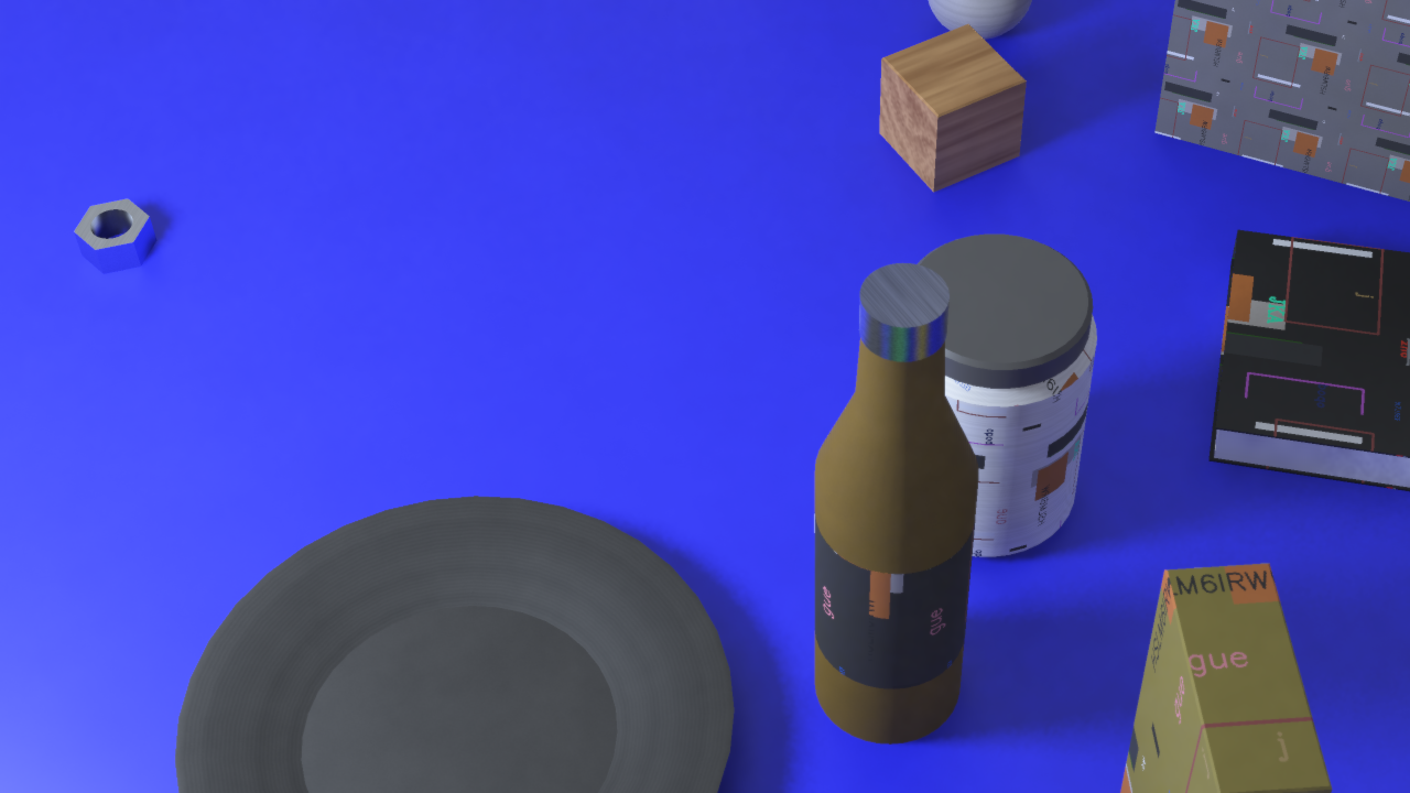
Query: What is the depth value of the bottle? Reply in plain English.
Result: Roughly 793 mm.
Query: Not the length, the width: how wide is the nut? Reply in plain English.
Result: Around 36 mm across.
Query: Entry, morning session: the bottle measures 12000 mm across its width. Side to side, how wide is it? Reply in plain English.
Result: It looks closer to 58 mm, so I'd double-check that 12000 mm.
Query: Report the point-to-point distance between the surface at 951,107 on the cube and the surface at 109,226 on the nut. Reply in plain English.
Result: Close to 419 mm.
